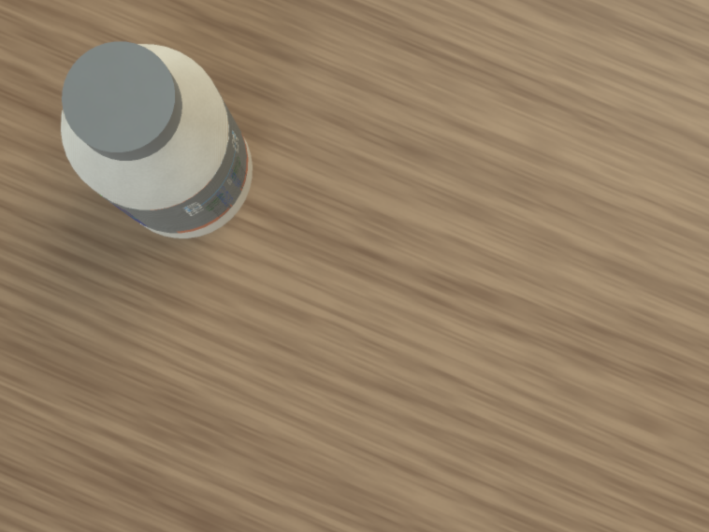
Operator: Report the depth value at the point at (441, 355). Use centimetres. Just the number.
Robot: 49.6
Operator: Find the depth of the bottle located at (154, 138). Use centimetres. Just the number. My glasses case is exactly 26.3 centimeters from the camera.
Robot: 38.7
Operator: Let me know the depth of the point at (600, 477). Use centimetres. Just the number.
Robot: 49
